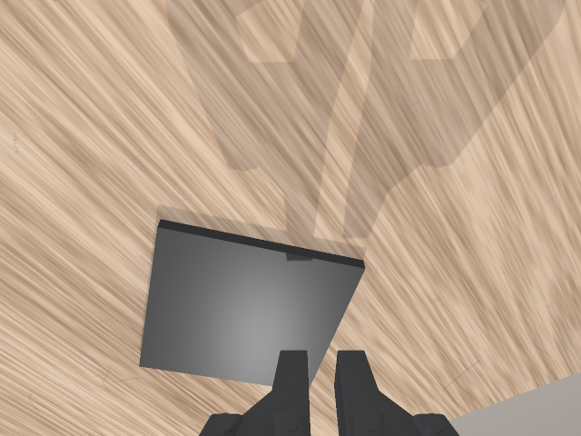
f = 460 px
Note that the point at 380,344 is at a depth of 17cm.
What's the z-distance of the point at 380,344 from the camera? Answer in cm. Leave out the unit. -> 17
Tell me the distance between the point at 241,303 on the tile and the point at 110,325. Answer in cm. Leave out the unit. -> 4.9
